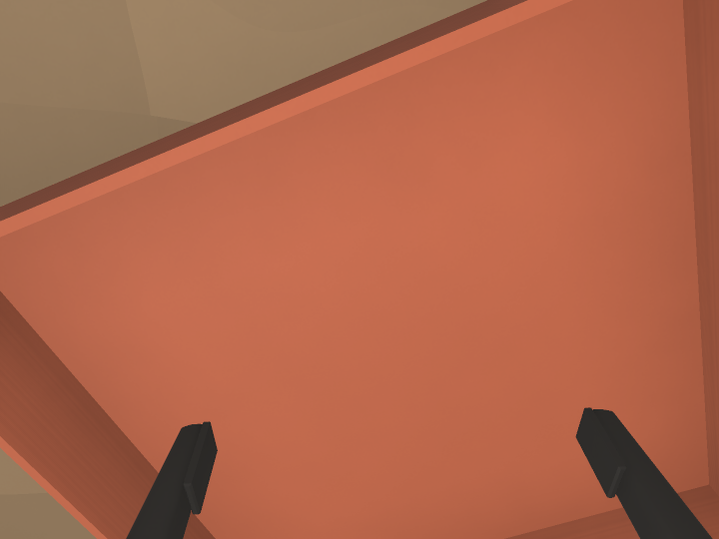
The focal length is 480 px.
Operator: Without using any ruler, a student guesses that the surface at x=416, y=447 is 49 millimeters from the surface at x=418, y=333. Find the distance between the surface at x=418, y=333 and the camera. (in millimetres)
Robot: 142
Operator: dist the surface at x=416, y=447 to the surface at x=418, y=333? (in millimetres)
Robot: 48
